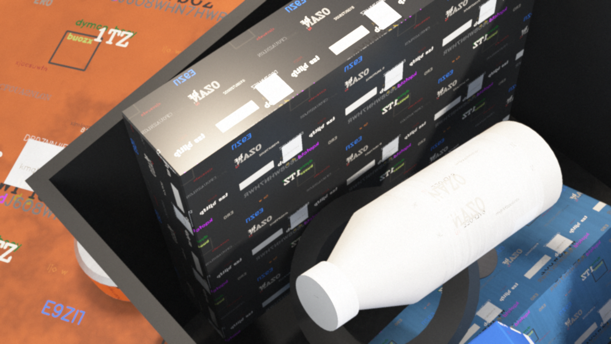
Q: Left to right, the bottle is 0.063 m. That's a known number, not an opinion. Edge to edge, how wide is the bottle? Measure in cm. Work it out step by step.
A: Actual size ≈ 6.3 cm (your figure)
Answer: 6.3 cm
